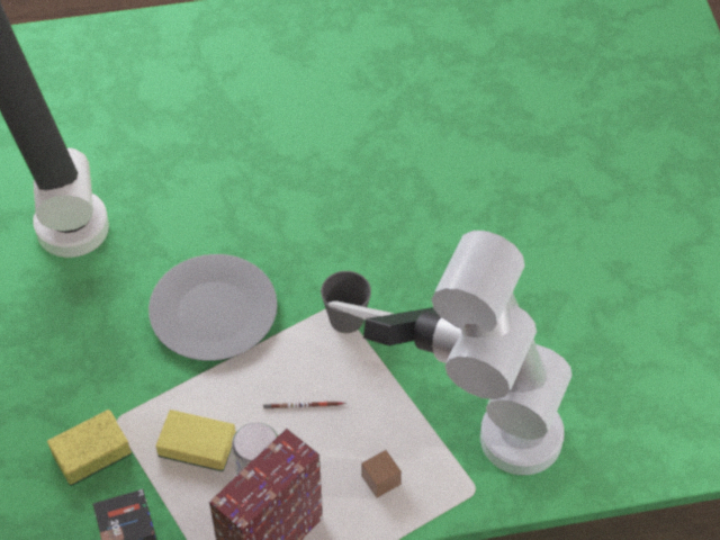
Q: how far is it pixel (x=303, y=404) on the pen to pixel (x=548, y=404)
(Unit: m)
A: 0.39
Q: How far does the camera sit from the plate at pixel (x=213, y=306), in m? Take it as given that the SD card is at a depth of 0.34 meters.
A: 2.42
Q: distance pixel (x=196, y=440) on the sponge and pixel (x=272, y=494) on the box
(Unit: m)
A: 0.27
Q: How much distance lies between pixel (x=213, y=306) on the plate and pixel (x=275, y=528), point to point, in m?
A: 0.46
